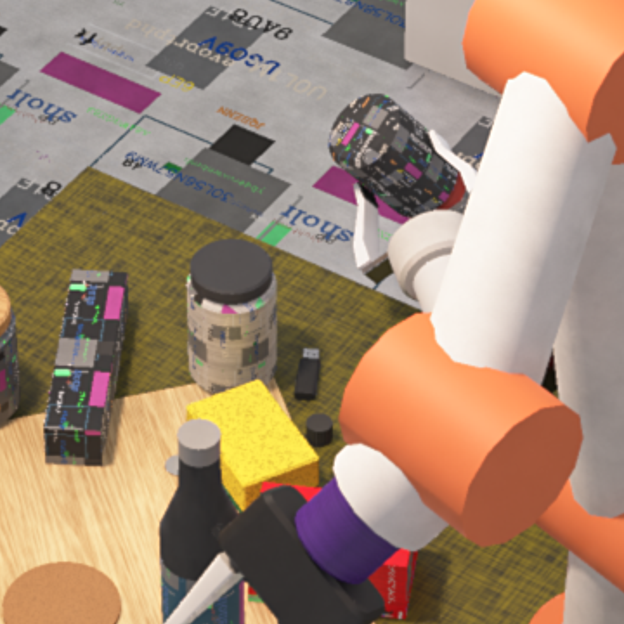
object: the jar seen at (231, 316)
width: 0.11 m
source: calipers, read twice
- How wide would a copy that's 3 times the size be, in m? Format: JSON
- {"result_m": 0.33}
